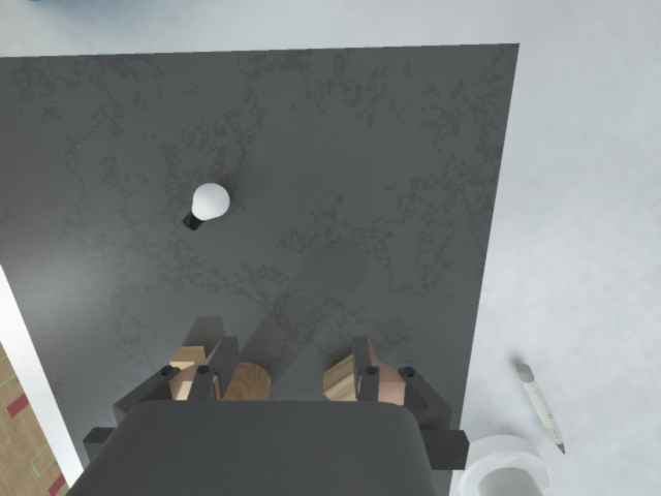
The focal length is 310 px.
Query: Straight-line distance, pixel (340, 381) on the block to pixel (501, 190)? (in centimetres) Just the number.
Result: 19.8
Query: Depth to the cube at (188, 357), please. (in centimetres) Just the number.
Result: 26.9
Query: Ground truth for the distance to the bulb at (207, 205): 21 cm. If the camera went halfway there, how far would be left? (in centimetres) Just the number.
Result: 10.5
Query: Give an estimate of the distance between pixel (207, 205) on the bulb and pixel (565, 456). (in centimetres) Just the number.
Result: 41.4
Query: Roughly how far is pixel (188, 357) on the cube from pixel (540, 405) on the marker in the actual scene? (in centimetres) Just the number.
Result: 31.2
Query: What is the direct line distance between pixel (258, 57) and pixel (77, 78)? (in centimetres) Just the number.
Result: 12.2
